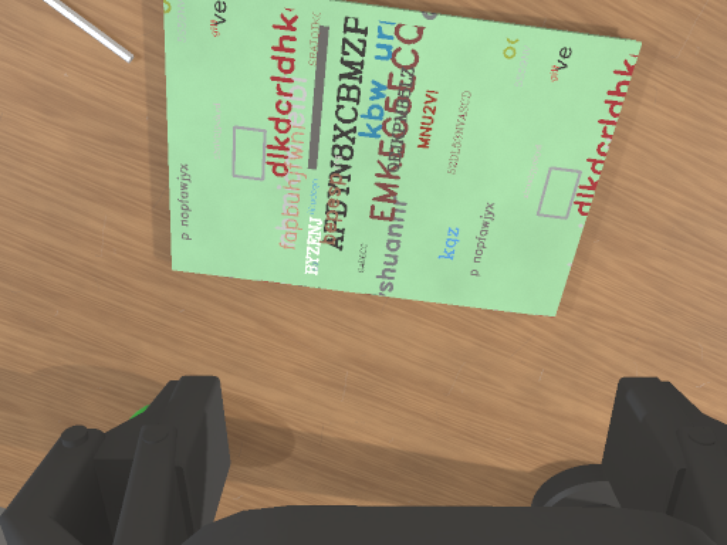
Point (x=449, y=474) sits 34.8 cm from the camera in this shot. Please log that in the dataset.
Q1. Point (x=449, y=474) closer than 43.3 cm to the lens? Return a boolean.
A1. true

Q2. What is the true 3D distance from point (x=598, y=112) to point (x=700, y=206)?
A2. ~6.9 cm

